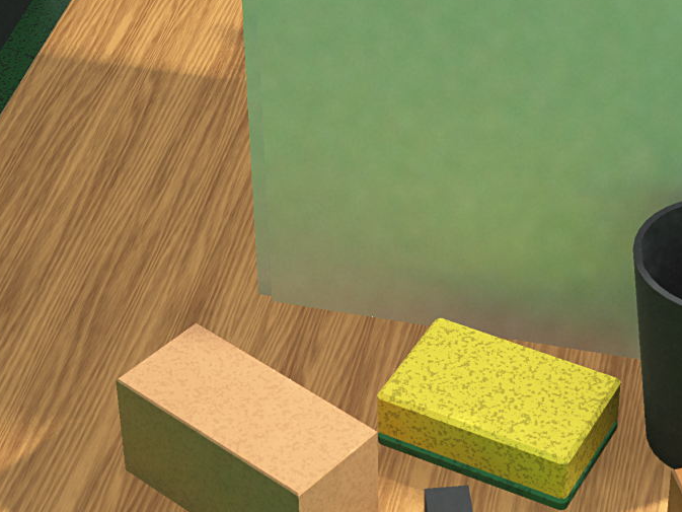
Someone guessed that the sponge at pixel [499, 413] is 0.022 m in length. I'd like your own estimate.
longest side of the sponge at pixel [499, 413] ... 0.095 m
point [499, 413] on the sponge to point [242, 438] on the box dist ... 0.114 m
